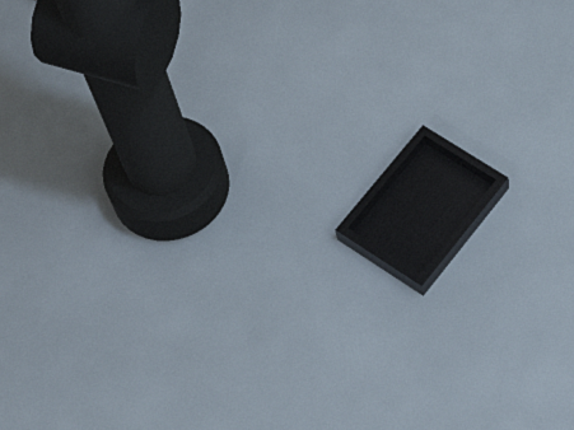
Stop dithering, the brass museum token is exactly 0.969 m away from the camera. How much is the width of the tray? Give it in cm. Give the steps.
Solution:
Depth ≈ 118.5 cm
Edge pixels: (377, 264), (466, 153)
Span in the image = √((466 − 377)² + (264 − 153)²) = 142 px
Focal length ≈ 1880 px
True span = depth × span in the image ÷ focal length = 118.5 × 142 ÷ 1880 = 9.0 cm
